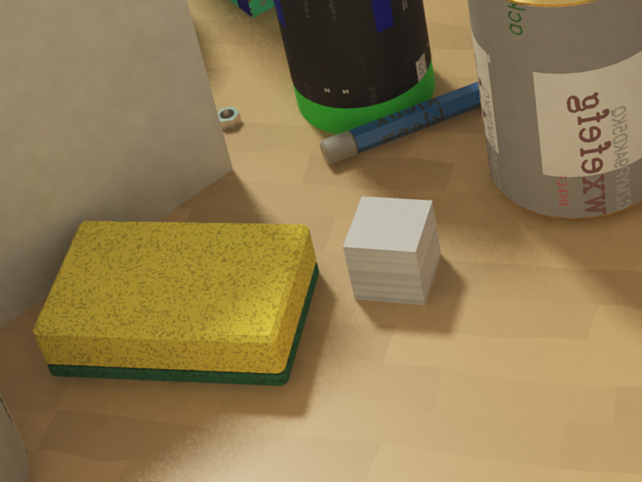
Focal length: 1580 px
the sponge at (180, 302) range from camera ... 58.8 centimetres
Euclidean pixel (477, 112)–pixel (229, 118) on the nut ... 11.2 centimetres
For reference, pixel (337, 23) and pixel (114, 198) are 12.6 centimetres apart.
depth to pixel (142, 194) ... 71.3 centimetres
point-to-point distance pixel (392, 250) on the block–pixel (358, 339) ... 4 centimetres
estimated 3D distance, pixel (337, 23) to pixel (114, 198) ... 12.6 centimetres
